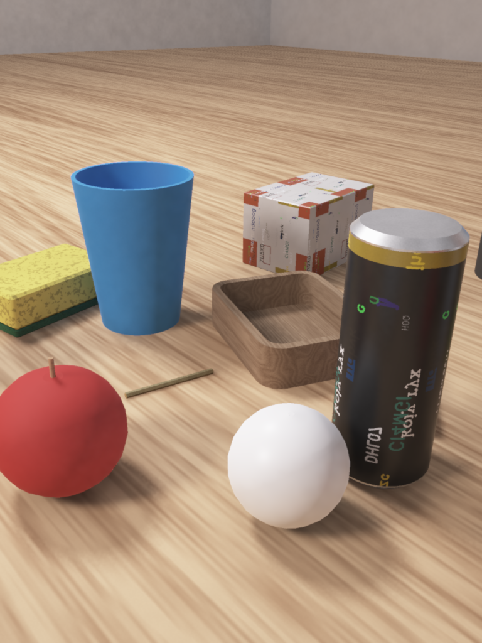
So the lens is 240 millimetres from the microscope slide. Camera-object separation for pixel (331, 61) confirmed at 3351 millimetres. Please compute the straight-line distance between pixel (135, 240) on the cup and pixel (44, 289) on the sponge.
I get 106 millimetres.
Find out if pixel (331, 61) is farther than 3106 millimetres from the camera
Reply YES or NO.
YES
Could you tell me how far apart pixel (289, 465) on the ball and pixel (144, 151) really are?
1045 millimetres
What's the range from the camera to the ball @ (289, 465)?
325 millimetres.
